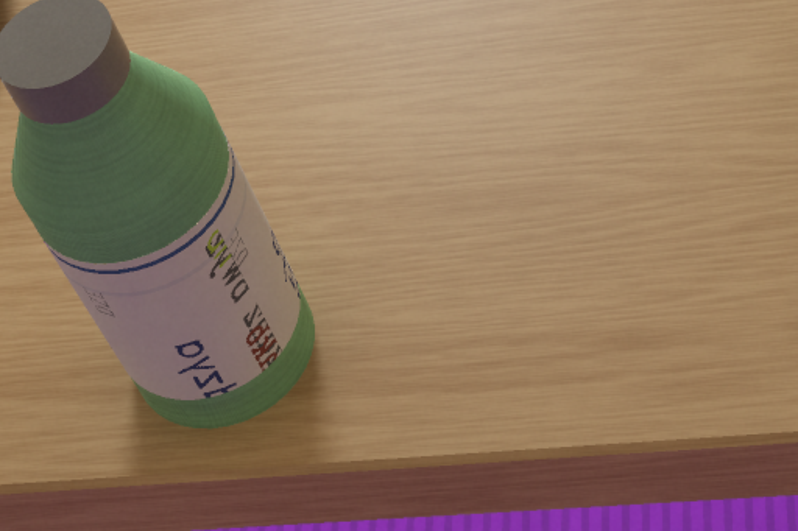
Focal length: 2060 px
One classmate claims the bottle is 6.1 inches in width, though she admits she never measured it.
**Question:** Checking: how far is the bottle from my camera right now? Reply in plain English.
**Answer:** The bottle sits 19.5 inches from the camera.

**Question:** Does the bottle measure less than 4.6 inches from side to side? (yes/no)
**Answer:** yes

